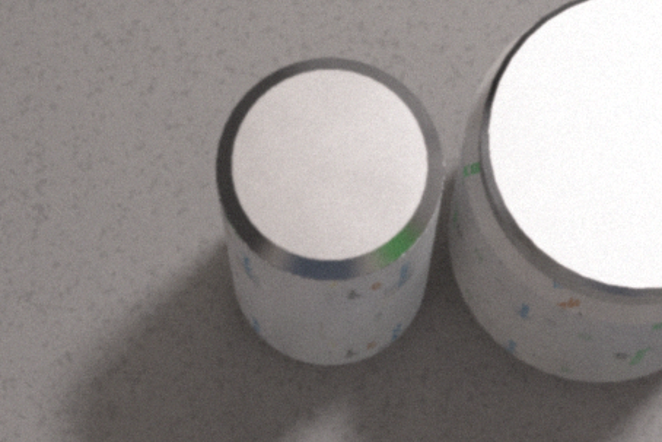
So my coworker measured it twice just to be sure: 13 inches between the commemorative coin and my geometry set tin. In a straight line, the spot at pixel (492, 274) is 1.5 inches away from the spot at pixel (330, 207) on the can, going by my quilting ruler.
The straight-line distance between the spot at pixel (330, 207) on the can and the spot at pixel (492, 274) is 1.5 inches.
